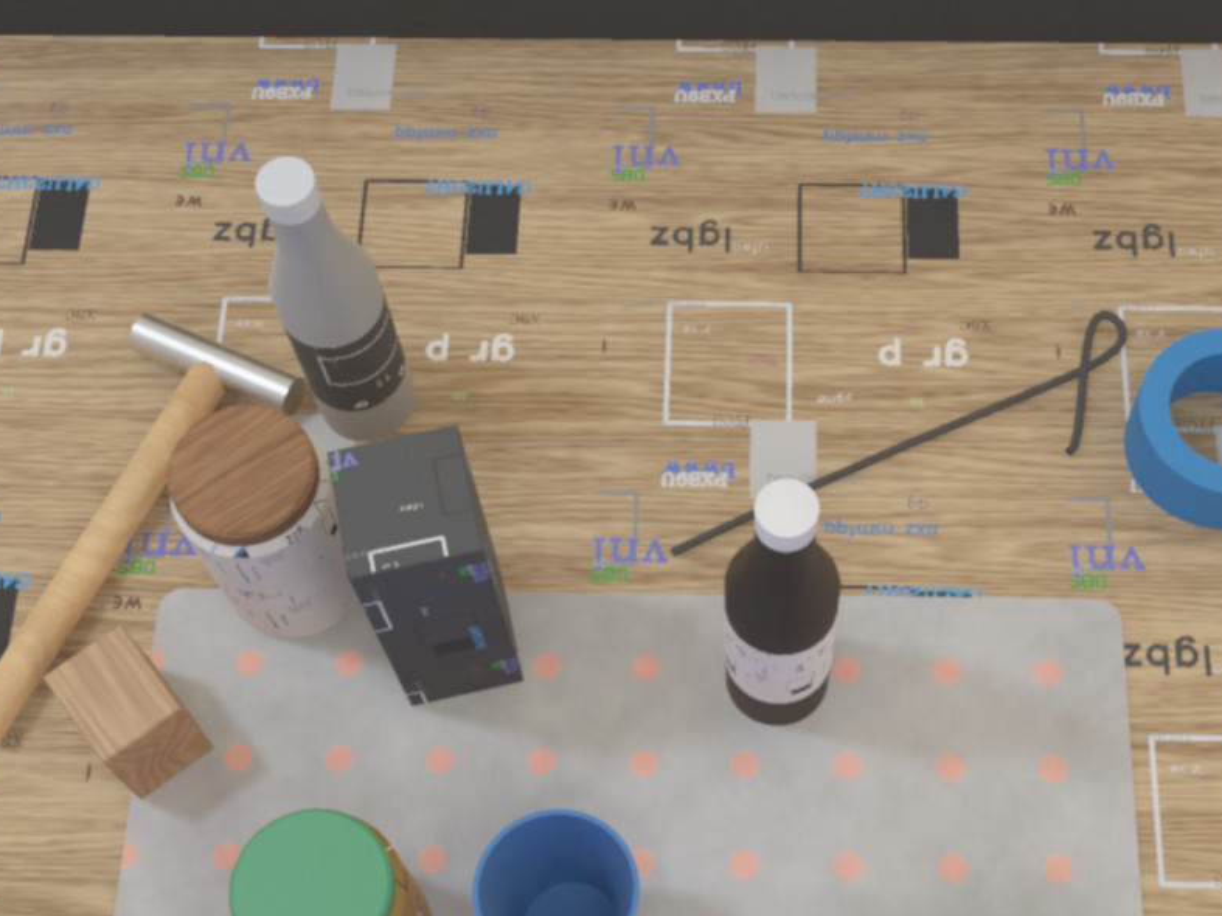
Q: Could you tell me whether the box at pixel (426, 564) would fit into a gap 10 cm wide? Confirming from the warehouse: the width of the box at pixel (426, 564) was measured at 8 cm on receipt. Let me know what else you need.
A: Yes.
